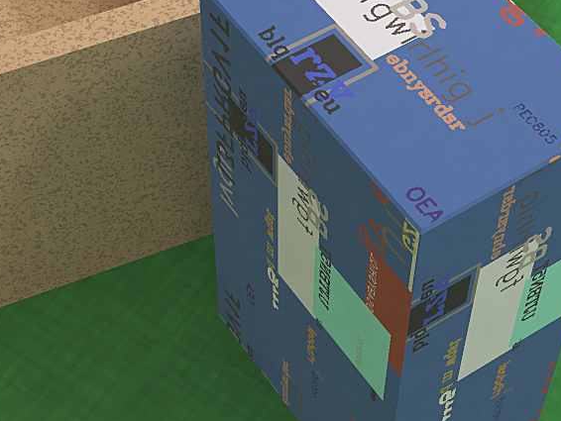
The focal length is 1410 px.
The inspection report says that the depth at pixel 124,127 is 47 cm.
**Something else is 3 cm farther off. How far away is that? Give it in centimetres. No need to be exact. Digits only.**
50

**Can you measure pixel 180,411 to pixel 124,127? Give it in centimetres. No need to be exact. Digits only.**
10

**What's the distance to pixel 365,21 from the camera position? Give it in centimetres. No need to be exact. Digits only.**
37

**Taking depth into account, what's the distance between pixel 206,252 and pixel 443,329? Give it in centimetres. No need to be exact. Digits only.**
17

